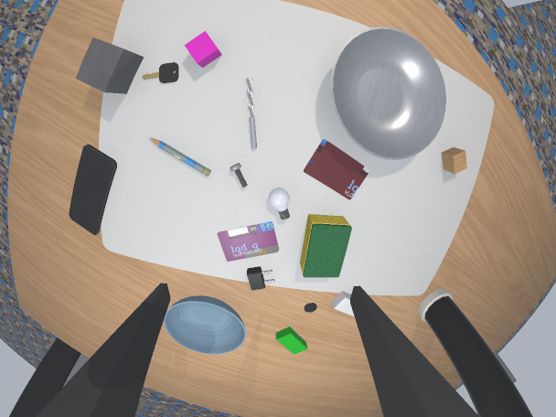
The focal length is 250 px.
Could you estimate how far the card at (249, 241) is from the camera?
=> 0.371m
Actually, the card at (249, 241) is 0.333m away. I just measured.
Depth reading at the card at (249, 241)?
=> 0.333m
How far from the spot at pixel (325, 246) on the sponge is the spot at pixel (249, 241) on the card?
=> 0.103m
